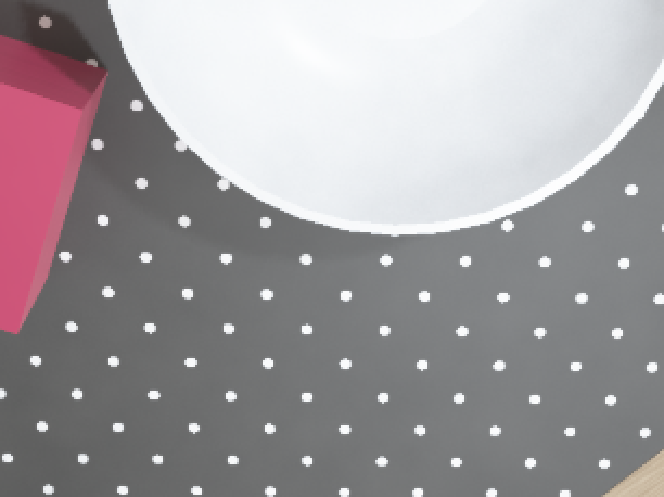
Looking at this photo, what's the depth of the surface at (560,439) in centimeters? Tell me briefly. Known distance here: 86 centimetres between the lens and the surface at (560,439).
It's 86 centimetres away.
